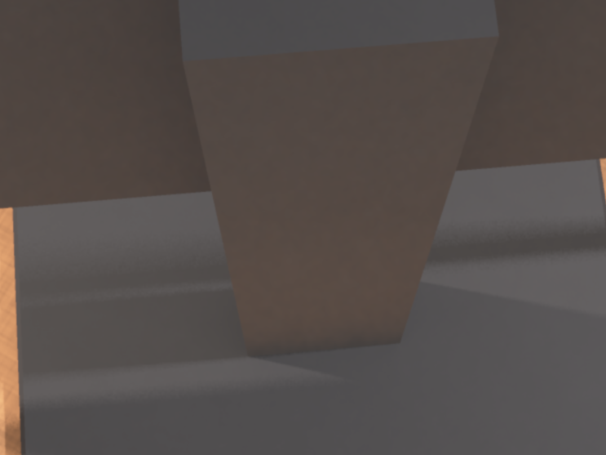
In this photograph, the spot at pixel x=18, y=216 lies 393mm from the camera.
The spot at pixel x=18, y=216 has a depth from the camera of 393mm.
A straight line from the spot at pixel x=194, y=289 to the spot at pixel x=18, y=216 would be 54mm long.
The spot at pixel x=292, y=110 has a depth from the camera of 205mm.
